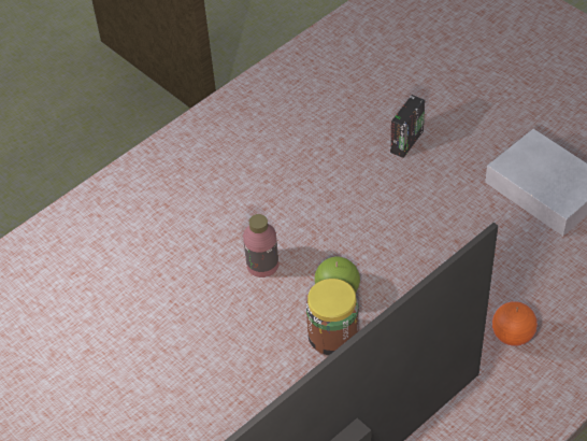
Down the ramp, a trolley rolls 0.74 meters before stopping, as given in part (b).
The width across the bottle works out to 0.05 meters.
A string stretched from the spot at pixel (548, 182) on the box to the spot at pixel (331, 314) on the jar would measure 0.49 meters.
